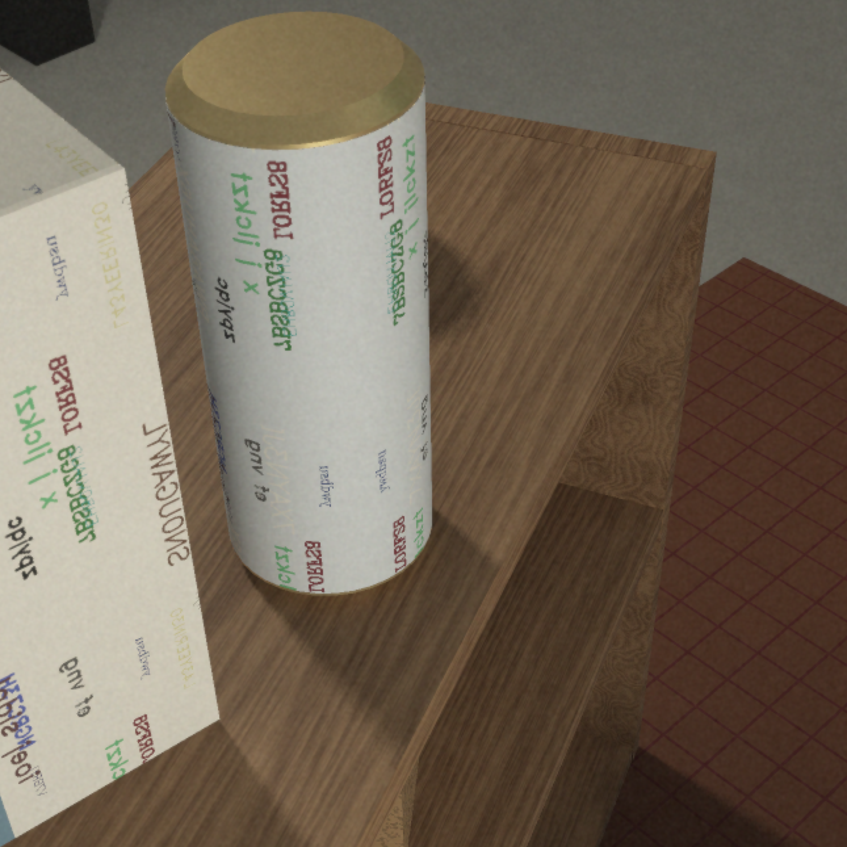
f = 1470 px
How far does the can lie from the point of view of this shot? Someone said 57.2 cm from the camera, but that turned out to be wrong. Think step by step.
Actual size ≈ 5.0 cm
Endpoints: (195, 305), (426, 302)
Size in the image = sqrt((426 - 195)^2 + (305 - 302)^2) = 231 px
Depth = focal length * actual size / size in the image = 1470 * 5.0 / 231 = 31.8 cm
